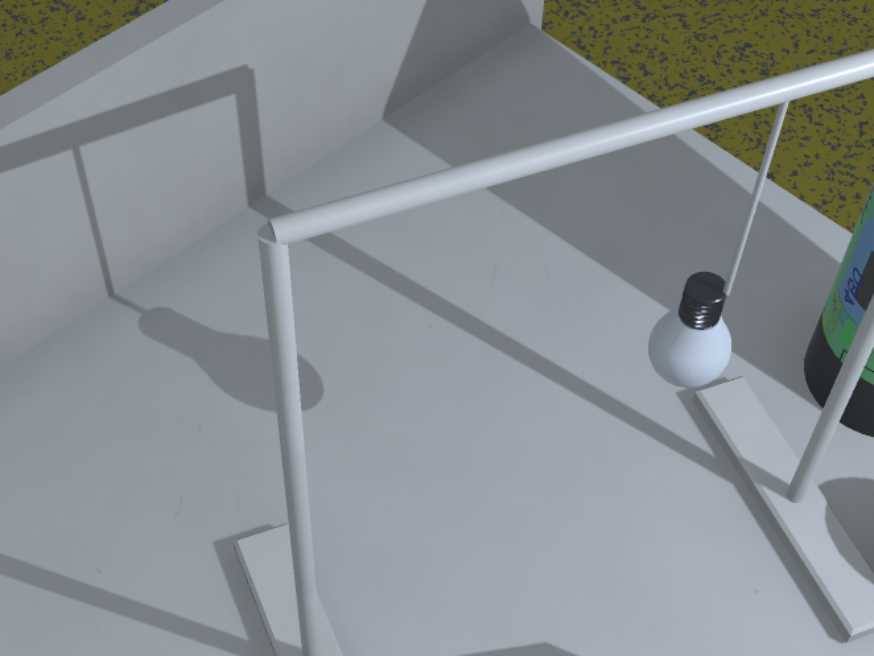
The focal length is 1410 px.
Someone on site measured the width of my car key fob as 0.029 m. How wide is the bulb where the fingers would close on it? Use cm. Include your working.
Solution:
Distance ≈ 56.9 cm
Edges: (652, 329), (728, 329)
Span in pixels = 728 − 652 = 76 px
Actual span = distance × span in pixels / focal length = 56.9 × 76 / 1410 = 3.1 cm
